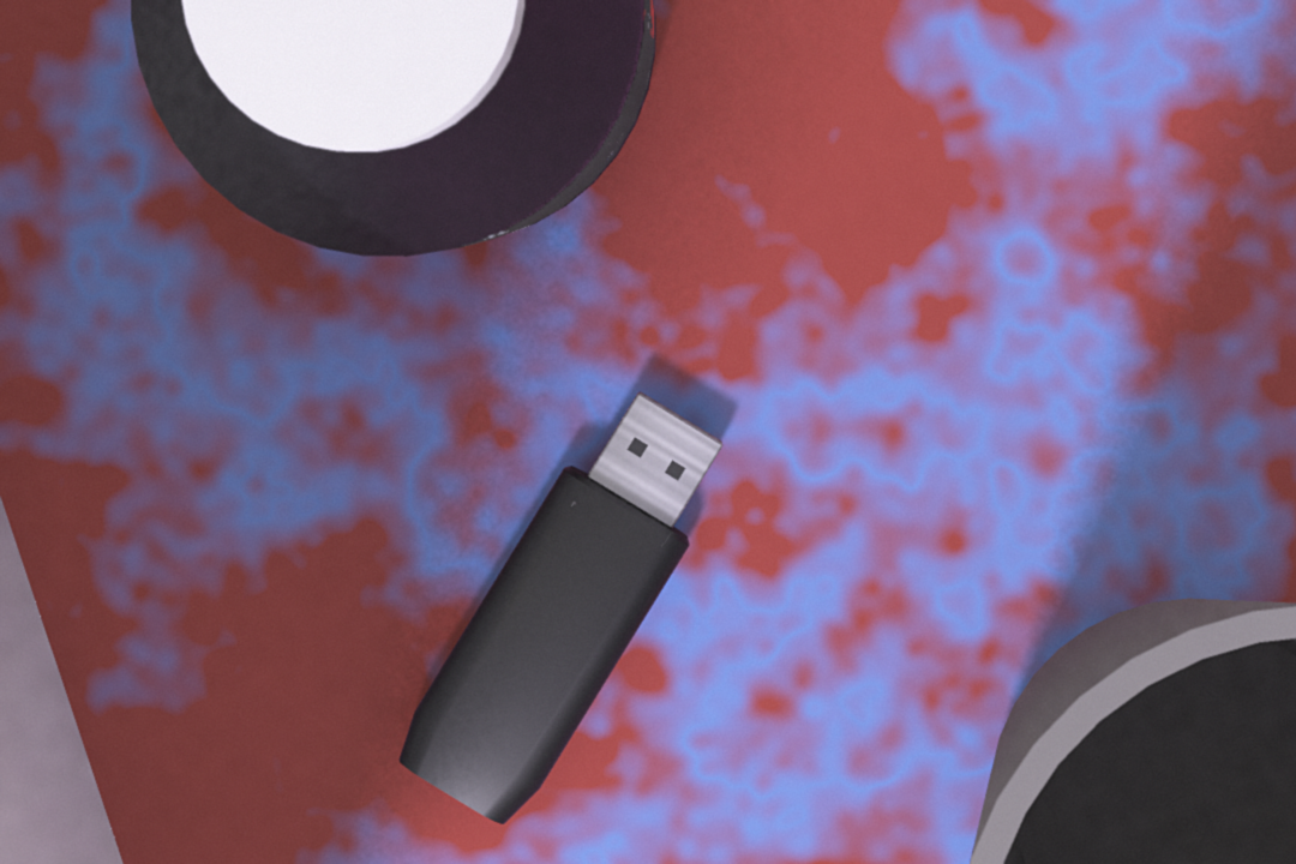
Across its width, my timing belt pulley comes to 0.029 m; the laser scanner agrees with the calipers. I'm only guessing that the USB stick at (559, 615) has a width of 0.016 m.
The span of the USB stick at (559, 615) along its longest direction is 0.053 m.
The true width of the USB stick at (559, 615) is 0.018 m.
